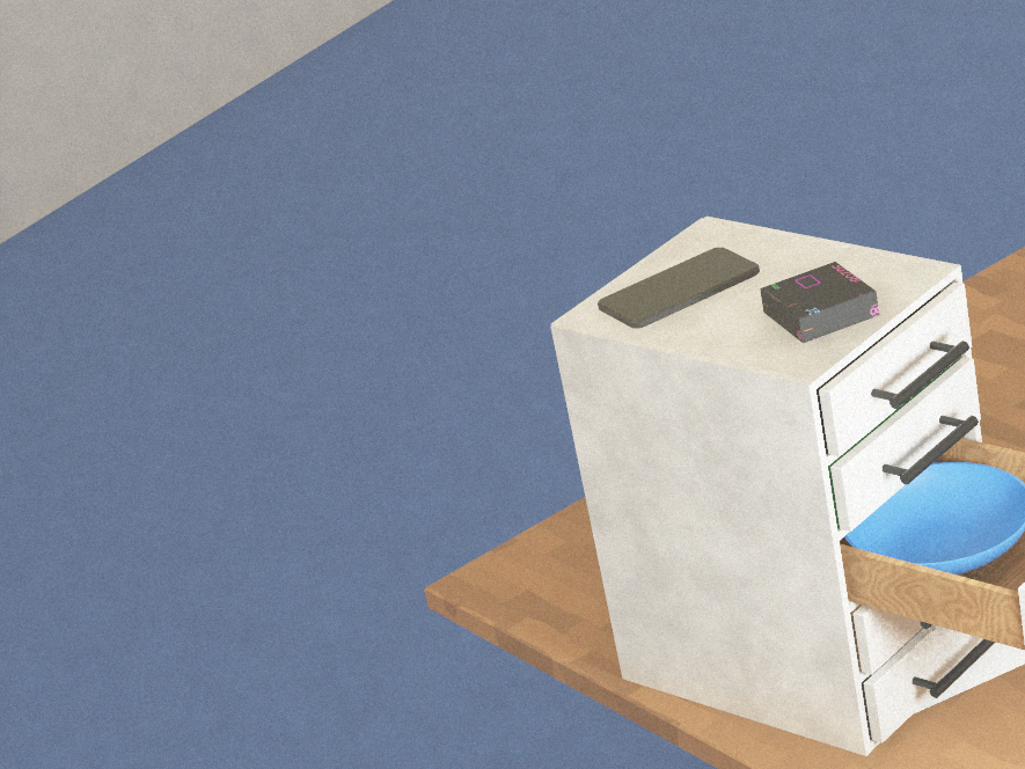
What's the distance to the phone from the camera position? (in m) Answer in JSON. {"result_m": 2.79}
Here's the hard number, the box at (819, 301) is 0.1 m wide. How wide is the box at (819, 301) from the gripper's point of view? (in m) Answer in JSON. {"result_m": 0.1}
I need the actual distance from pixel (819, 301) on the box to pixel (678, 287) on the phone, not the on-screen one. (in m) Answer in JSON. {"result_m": 0.19}
